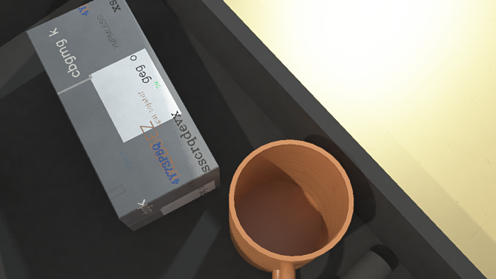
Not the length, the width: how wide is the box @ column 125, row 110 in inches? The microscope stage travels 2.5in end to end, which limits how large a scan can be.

3.2in

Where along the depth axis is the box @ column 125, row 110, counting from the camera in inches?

14.2in

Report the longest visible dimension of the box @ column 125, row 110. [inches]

7.1in

